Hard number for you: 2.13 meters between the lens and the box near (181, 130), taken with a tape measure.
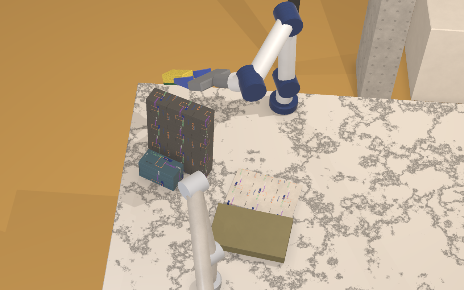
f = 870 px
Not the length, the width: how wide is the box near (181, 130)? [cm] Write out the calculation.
Depth ≈ 213.0 cm (from the question)
Edges: (147, 121), (212, 146)
Size in the image = √((212 - 147)² + (146 - 121)²) = 70 px
Real size = depth × size in the image / focal length = 213.0 × 70 / 870 = 17.1 cm
